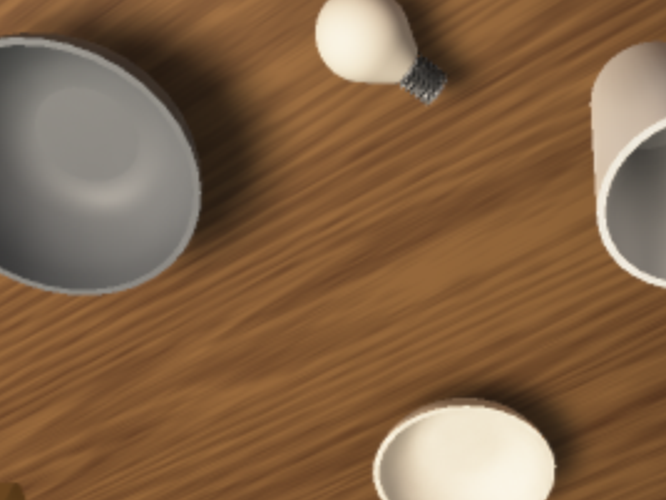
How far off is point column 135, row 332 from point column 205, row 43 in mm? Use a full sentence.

Going straight from point column 205, row 43 to point column 135, row 332 covers 169 mm.

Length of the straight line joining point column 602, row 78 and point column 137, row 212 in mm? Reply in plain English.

Straight-line distance, point column 602, row 78 to point column 137, row 212: 225 mm.

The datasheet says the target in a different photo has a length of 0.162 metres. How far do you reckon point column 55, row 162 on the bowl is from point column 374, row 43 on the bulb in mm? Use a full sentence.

The vector from point column 55, row 162 on the bowl to point column 374, row 43 on the bulb has a length of 172 mm.

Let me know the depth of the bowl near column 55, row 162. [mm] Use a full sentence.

In camera coordinates, the bowl near column 55, row 162 has a depth of 451 mm.

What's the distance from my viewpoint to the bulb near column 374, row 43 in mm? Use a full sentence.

The distance between the lens and the bulb near column 374, row 43 is 368 mm.

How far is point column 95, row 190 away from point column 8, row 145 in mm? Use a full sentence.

As the crow flies, point column 95, row 190 to point column 8, row 145 is 42 mm.

